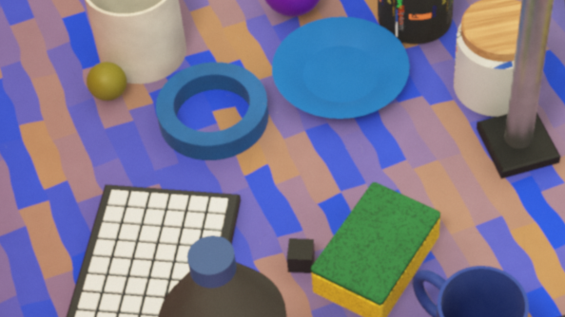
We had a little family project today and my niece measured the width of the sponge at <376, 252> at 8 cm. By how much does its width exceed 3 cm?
That comes to 5 cm.
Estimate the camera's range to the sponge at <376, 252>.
The sponge at <376, 252> has a depth from the camera of 113.1 cm.
